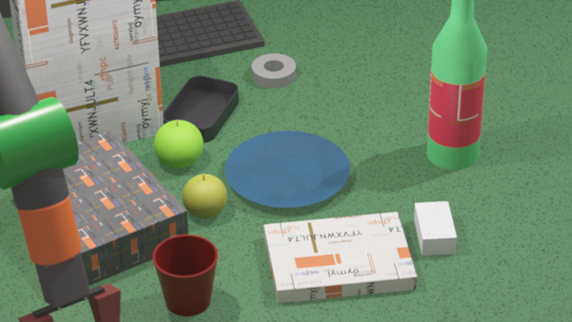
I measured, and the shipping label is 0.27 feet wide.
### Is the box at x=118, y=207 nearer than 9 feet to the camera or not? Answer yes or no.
Yes

